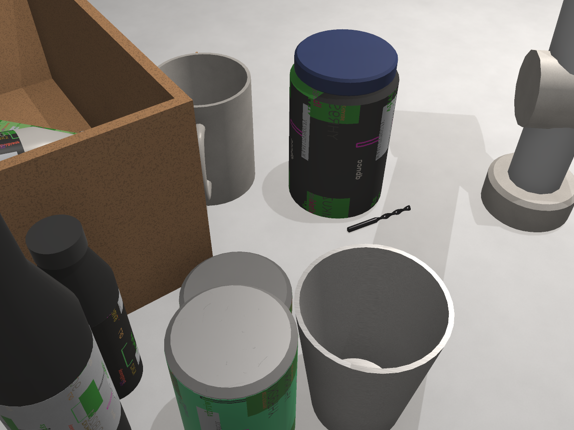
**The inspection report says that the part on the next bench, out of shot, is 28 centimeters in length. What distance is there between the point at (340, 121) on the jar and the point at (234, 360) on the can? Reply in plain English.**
Close to 22.2 centimeters.

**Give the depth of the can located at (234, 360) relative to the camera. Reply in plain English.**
Around 30.5 centimeters.

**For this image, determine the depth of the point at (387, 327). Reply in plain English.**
39.7 centimeters or so.

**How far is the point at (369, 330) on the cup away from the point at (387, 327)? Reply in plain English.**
~1.5 centimeters

